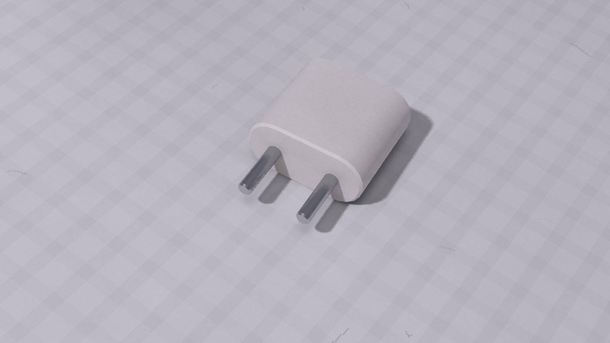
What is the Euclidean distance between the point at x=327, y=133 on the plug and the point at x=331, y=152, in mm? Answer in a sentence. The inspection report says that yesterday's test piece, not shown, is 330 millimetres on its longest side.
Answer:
The direct distance between the point at x=327, y=133 on the plug and the point at x=331, y=152 works out to 7 millimetres.
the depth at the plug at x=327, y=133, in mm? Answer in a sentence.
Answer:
The distance between the lens and the plug at x=327, y=133 is 265 millimetres.
